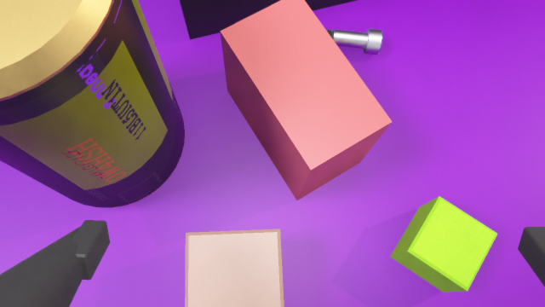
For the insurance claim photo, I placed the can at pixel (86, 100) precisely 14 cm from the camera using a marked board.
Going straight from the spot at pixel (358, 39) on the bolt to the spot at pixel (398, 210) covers 10 cm.
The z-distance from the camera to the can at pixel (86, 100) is 14 cm.
